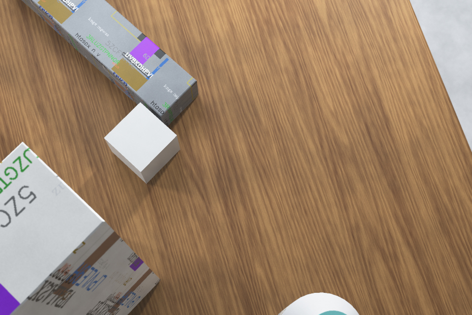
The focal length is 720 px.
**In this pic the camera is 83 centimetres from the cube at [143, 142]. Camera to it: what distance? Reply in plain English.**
The cube at [143, 142] has a depth from the camera of 83 centimetres.

